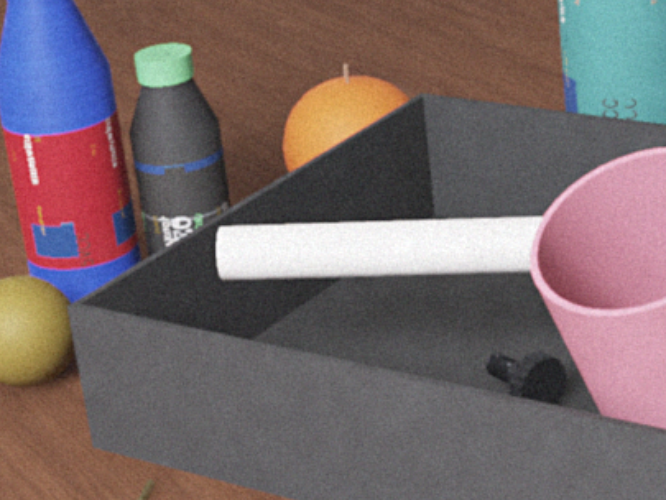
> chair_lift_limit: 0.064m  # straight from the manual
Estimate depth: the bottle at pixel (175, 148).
Somewhere near 1.162m.
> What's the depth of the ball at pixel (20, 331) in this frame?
About 1.09m.
